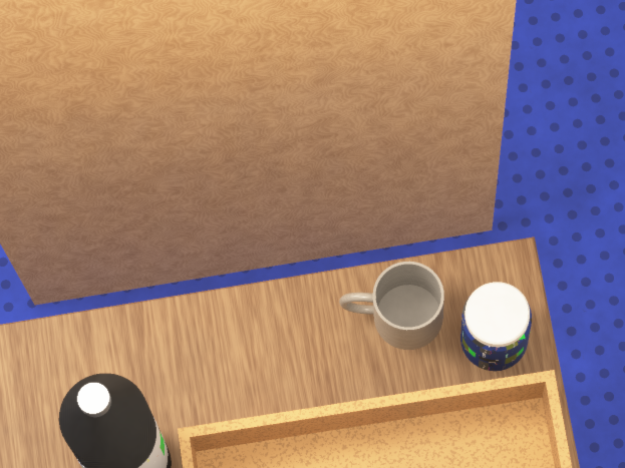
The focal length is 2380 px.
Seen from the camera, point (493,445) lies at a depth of 2.55 m.
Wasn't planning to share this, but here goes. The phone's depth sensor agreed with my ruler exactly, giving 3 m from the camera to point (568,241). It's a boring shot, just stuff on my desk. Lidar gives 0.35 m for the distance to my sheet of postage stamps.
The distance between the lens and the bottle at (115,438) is 2.11 m.
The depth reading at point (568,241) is 3 m.
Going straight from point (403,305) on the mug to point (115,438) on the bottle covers 0.39 m.
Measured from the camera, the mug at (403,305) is 2.38 m away.
